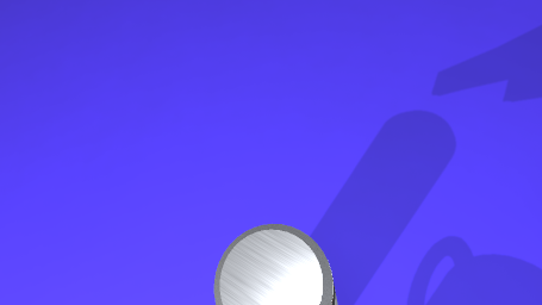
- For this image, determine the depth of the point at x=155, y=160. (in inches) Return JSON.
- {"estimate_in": 14.1}
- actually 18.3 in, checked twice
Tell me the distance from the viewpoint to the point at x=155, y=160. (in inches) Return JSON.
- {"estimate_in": 18.3}
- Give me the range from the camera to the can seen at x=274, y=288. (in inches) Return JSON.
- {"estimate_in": 7.6}
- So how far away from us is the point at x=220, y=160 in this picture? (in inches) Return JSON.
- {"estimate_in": 17.6}
